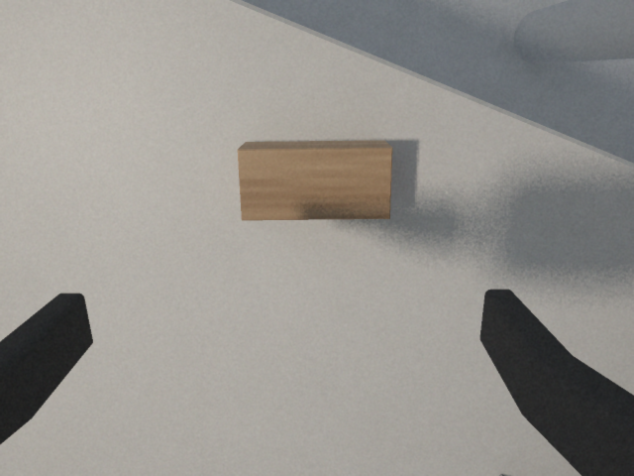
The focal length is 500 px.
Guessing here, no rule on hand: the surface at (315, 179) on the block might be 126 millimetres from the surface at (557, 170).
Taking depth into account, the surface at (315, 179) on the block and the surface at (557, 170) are 116 millimetres apart.
